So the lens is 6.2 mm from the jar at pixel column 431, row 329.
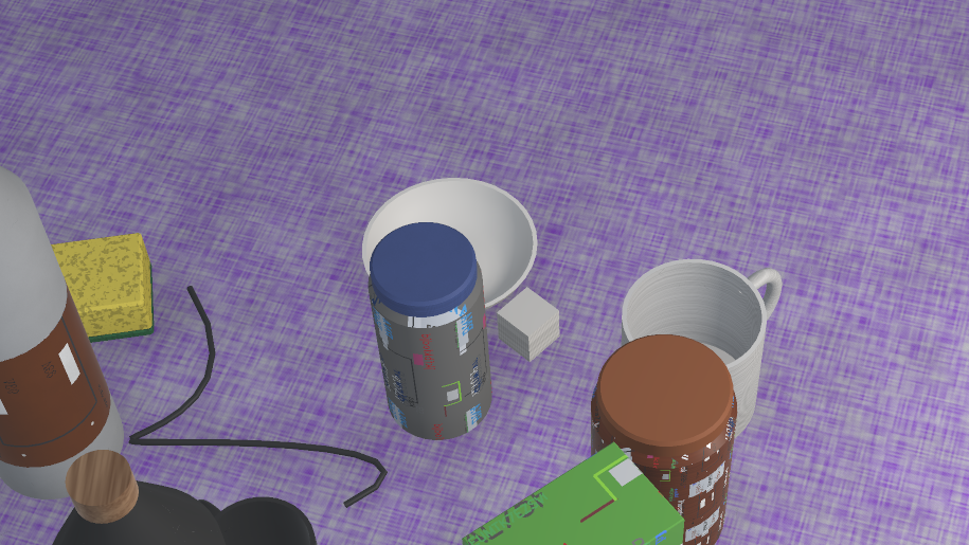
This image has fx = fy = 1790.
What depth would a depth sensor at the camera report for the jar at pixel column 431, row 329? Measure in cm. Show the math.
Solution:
6.2 mm can't be right, so I'll go by the picture.
Real span ≈ 6.7 cm
Opposite edges: (377, 339), (485, 322)
Span in the image = √((485 - 377)² + (339 - 322)²) = 109 px
Distance from the camera = focal length · real span / span in the image = 1790 · 6.7 / 109 = 110.0 cm
